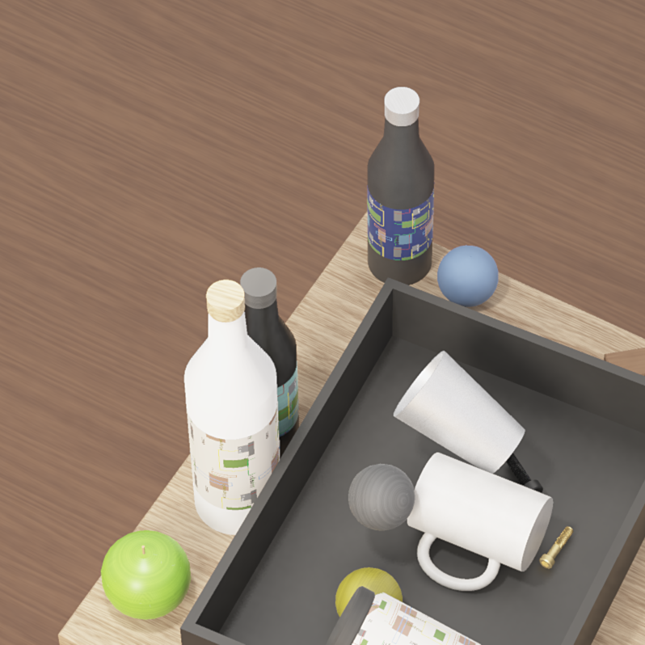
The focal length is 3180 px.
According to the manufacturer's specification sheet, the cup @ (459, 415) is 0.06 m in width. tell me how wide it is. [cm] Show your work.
Physical size = 6.0 cm, as given
So the width is 6.0 cm.
